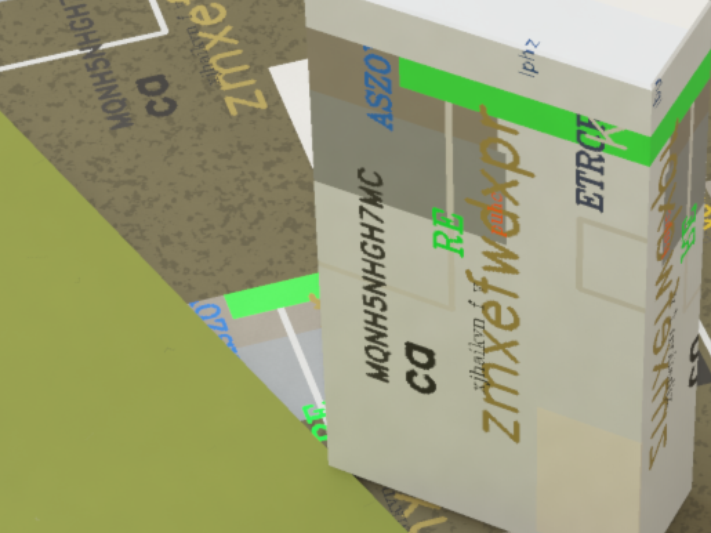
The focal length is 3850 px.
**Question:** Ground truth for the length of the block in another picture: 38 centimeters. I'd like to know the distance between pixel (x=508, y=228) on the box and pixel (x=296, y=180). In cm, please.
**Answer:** ~19.4 centimeters

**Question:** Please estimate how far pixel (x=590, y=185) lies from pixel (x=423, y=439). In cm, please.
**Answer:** Roughly 12.3 centimeters.

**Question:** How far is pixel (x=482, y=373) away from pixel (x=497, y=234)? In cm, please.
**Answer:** 5.3 centimeters

